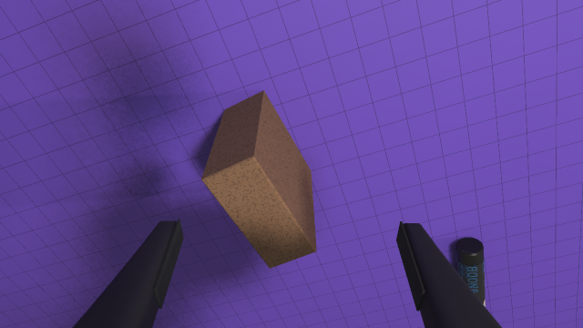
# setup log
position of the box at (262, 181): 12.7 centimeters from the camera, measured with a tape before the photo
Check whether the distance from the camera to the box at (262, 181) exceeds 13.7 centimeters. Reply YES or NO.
NO
